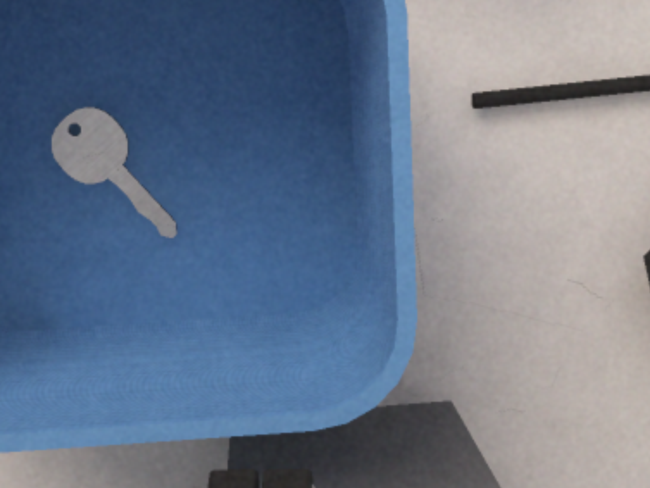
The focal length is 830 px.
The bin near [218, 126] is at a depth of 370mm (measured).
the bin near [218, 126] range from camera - 370mm
